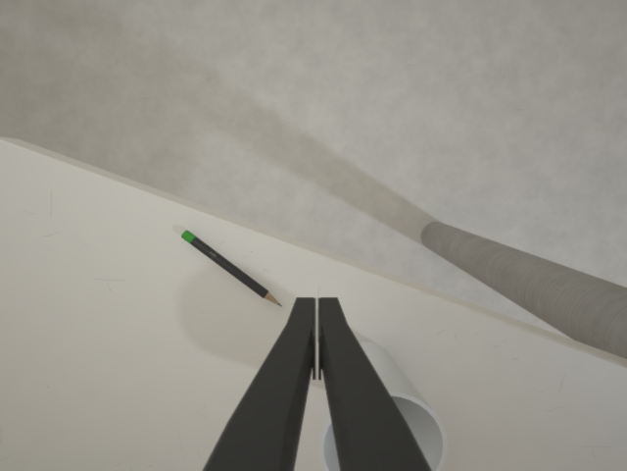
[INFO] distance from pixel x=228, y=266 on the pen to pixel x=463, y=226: 89.2 centimeters.
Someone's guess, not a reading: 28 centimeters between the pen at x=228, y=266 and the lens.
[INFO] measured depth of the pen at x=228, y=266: 26.6 centimeters.
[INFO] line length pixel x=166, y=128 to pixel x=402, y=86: 70.1 centimeters.
